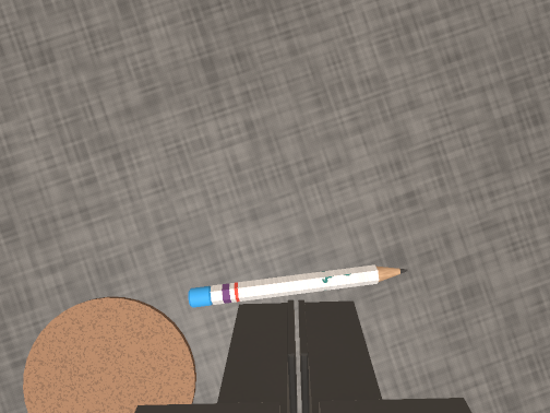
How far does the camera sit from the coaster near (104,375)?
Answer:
Roughly 201 millimeters
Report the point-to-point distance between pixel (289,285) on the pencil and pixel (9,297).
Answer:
Roughly 150 millimeters
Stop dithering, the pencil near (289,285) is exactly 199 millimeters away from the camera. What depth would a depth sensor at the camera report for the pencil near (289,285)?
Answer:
199 millimeters
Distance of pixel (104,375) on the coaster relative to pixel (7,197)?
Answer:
Roughly 108 millimeters
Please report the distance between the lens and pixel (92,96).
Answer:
Roughly 215 millimeters
